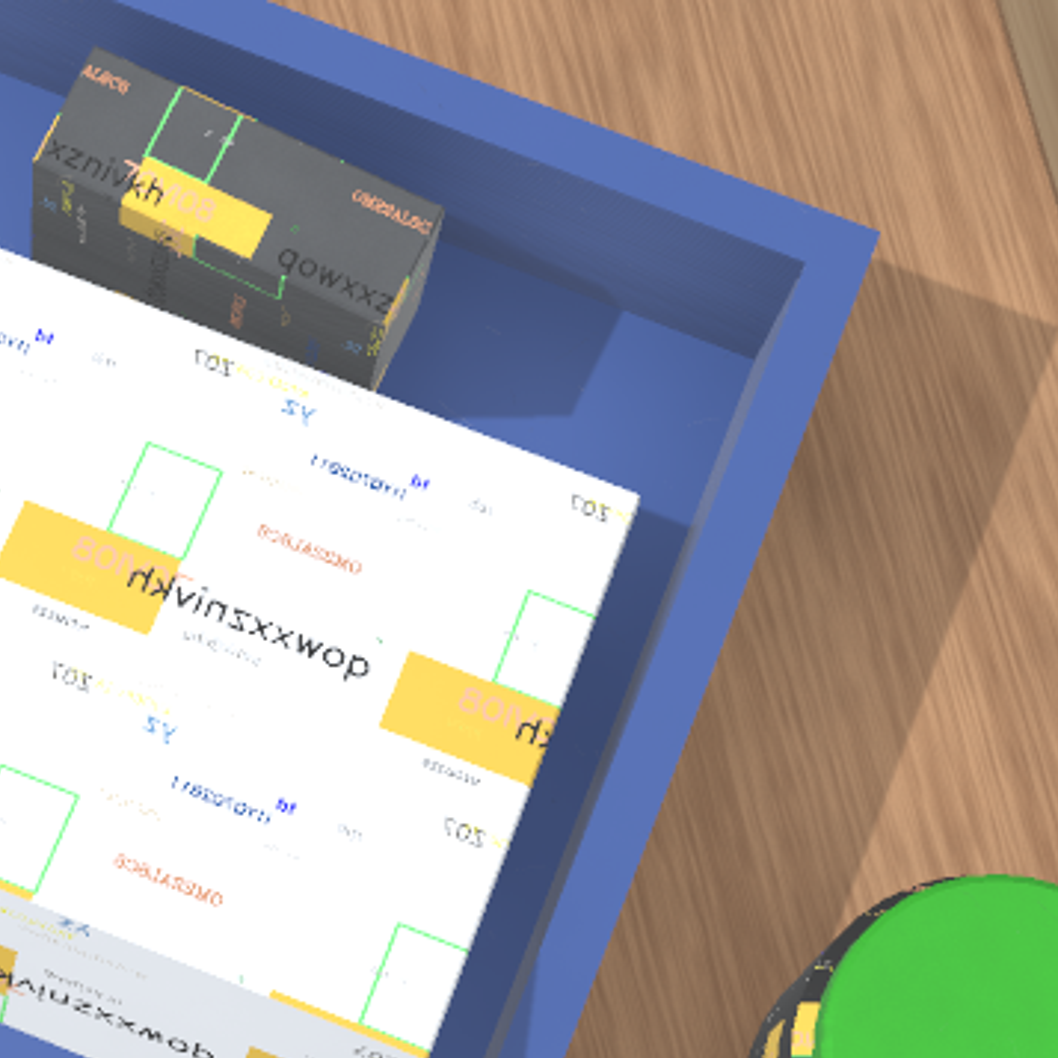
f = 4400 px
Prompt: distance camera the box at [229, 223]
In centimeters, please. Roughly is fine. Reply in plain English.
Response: The z-distance from the camera to the box at [229, 223] is 102cm.

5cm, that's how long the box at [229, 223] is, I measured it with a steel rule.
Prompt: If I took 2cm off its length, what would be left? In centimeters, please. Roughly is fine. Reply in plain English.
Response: It works out to 3cm.

